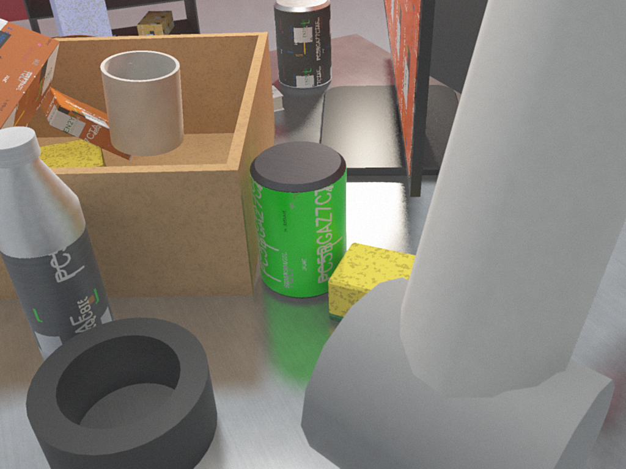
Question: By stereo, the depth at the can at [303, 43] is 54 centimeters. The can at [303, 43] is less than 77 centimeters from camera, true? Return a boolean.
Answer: True

